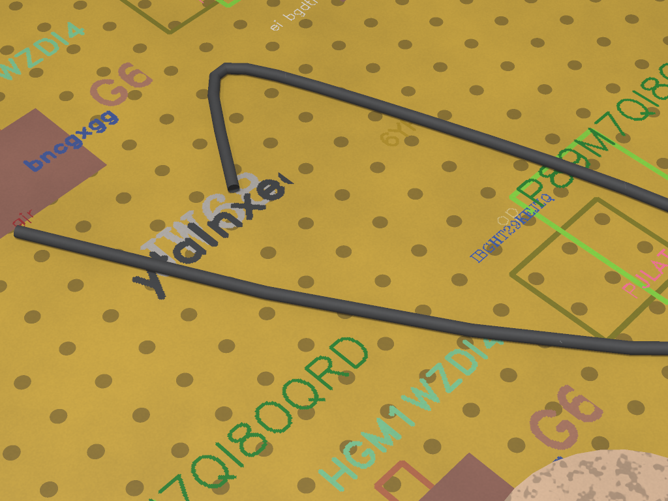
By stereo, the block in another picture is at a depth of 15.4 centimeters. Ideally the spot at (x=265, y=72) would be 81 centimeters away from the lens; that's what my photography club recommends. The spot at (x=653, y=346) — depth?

approx. 43.8 centimeters

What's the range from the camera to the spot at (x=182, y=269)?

approx. 45.8 centimeters

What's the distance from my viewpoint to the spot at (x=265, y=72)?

approx. 51.8 centimeters

